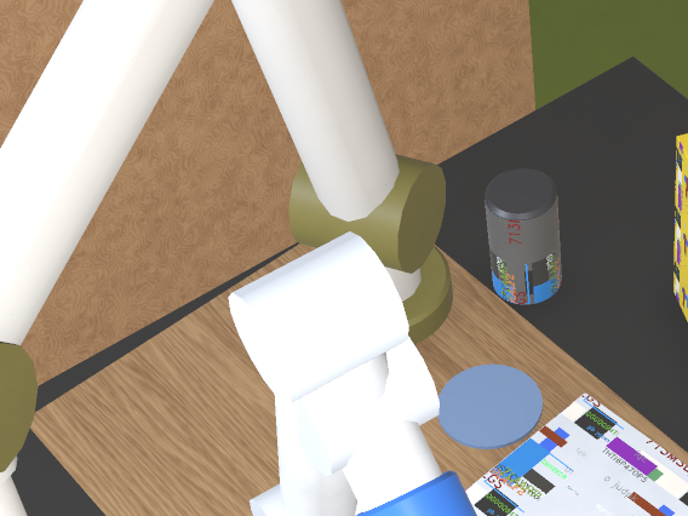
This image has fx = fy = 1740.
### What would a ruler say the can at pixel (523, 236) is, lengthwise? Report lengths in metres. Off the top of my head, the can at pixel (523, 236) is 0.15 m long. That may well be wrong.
0.13 meters

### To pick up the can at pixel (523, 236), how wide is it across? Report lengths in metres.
0.07 meters

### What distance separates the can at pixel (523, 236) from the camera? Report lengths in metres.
1.58 meters

